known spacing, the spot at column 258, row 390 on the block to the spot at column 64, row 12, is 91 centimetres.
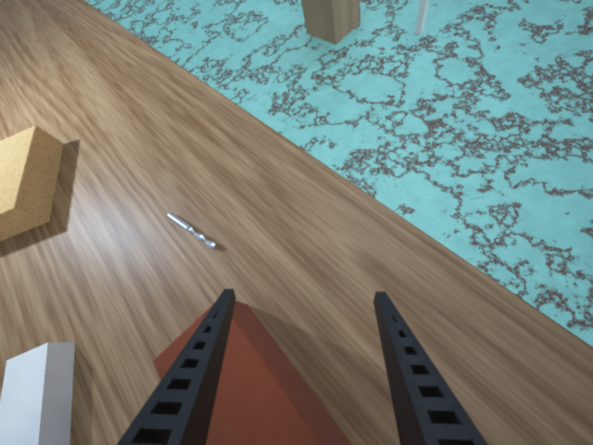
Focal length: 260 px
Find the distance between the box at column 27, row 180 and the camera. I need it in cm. 32.3 cm
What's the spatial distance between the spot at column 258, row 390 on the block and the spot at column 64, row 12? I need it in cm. 91 cm
